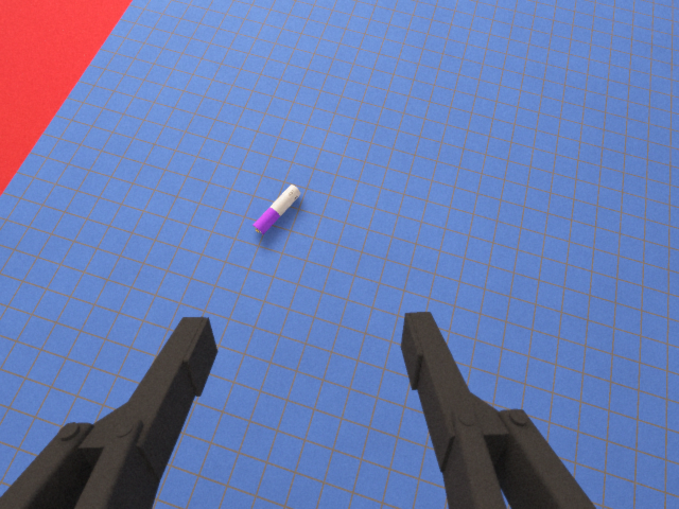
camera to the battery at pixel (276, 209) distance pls 24 cm
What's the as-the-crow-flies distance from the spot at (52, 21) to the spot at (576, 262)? 165 cm
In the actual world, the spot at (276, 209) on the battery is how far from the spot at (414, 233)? 11 cm
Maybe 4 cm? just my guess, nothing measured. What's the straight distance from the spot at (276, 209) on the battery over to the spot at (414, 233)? 11 cm
